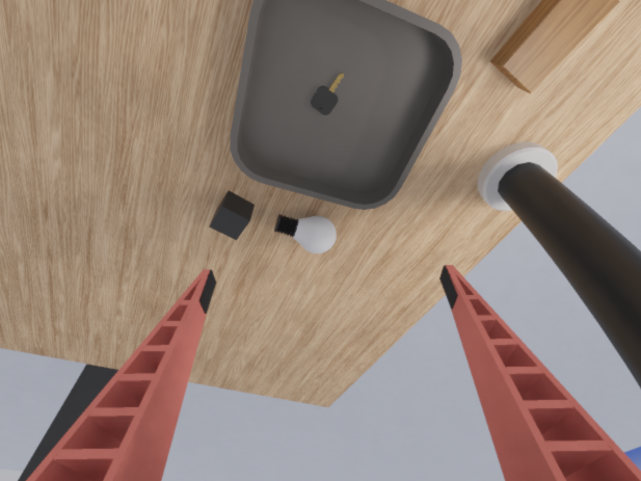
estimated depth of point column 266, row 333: 0.618 m
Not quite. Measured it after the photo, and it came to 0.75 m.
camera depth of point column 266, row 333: 0.75 m
